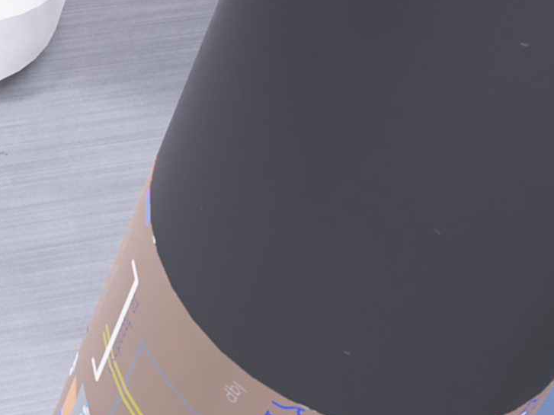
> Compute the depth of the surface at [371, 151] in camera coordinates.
0.435 metres
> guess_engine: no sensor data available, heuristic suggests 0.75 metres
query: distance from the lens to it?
0.435 metres
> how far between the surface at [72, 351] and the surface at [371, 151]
0.248 metres
